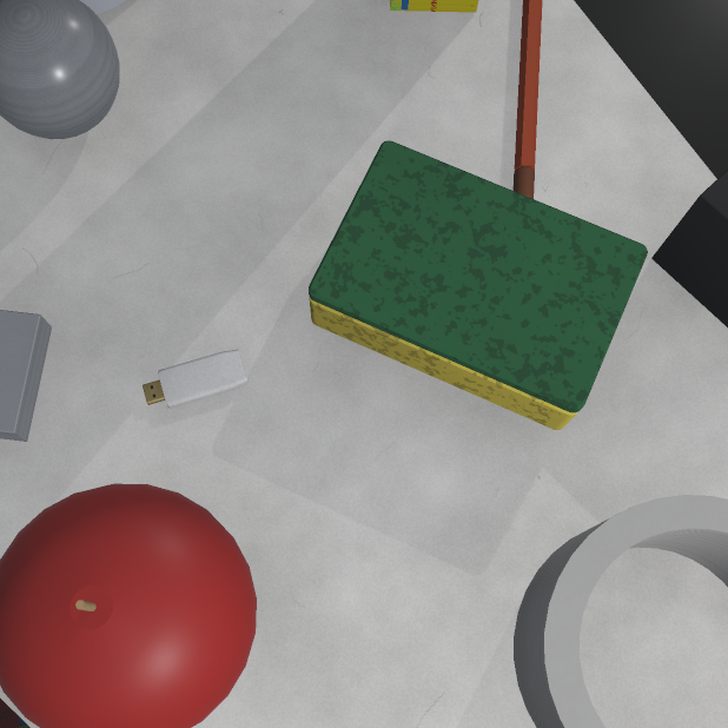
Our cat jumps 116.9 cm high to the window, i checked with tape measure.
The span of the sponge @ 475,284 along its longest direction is 10.4 cm.
